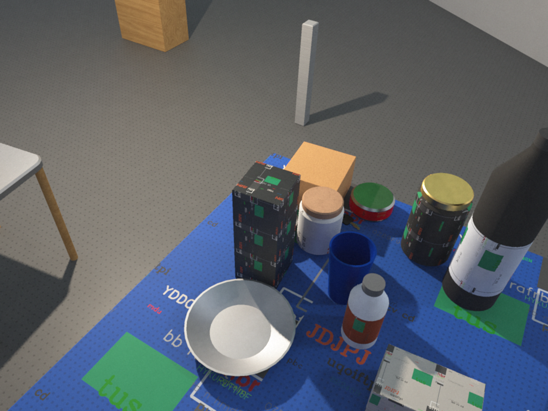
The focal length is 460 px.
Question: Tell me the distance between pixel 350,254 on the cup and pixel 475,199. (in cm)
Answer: about 152.7 cm

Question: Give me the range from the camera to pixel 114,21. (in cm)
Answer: about 334.6 cm

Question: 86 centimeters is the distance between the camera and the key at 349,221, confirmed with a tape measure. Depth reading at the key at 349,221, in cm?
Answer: 86 cm

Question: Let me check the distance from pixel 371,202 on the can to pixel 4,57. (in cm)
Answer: about 286.9 cm

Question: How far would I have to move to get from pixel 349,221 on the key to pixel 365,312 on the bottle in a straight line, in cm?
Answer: about 27.5 cm

